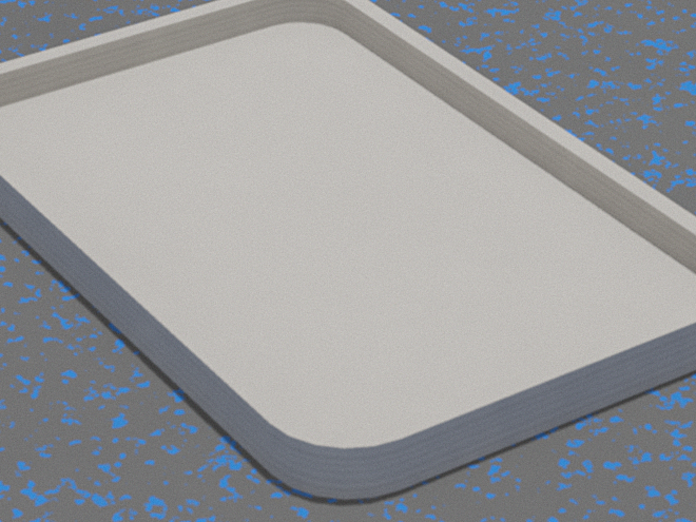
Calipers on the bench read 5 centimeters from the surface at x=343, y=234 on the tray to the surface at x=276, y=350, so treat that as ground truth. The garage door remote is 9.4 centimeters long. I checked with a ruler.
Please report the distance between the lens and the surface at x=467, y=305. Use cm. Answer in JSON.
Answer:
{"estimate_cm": 57}
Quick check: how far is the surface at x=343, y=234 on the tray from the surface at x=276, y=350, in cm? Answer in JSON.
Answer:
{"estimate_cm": 5}
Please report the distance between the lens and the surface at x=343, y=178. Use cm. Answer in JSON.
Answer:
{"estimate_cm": 62}
